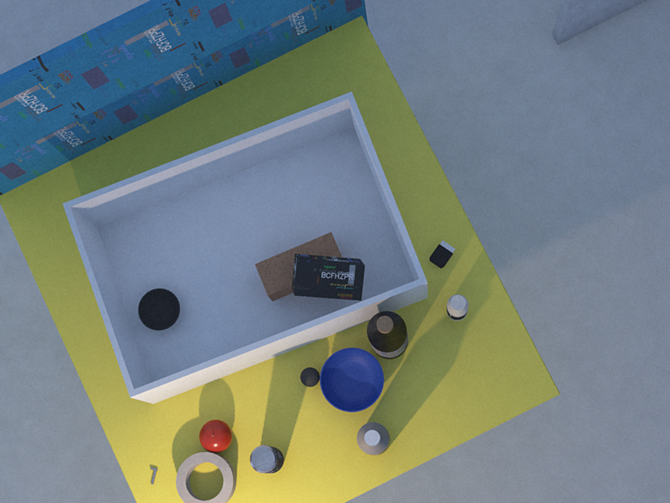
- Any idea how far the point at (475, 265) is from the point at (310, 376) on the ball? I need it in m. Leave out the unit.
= 0.41
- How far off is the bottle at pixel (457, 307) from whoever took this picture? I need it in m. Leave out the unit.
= 2.66
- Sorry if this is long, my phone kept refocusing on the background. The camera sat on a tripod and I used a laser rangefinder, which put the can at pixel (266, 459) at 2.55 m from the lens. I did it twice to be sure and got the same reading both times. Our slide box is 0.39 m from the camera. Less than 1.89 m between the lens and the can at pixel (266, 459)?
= No.
